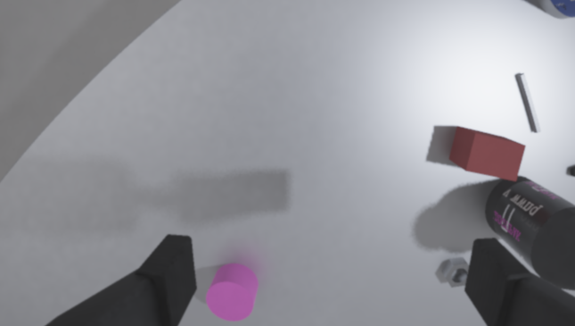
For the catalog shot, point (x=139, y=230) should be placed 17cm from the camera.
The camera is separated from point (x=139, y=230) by 27.4cm.
